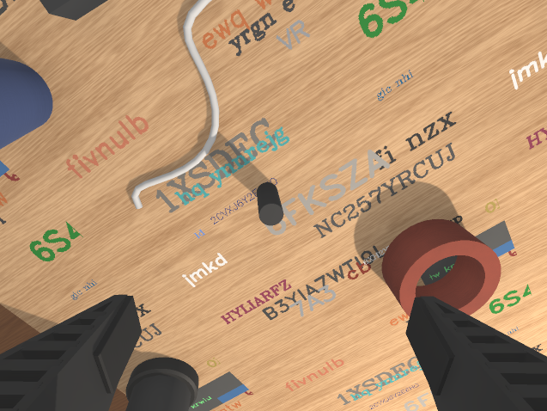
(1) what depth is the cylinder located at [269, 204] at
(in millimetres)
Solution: ~278 mm
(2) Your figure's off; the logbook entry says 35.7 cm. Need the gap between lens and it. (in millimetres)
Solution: 357 mm
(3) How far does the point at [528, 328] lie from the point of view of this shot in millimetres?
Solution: ~577 mm
